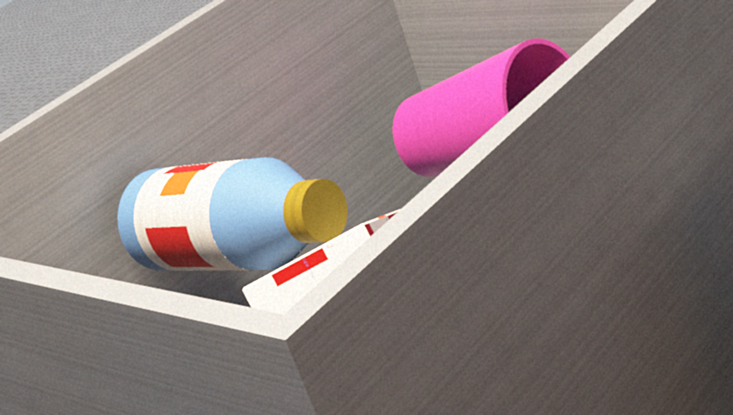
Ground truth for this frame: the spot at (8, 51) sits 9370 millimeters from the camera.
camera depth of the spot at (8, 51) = 9370 millimeters
